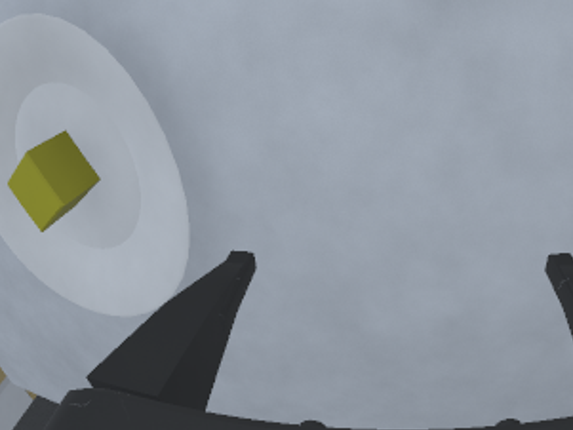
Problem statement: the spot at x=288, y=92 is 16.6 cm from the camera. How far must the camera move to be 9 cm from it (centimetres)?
7.6
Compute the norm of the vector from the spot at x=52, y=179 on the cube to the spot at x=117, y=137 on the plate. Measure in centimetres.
3.9
